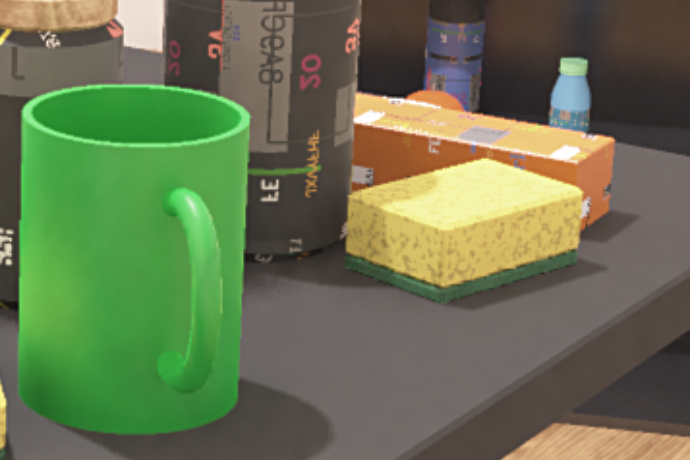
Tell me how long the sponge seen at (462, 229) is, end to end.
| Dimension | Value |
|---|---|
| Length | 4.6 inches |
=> 4.6 inches
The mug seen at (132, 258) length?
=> 6 inches
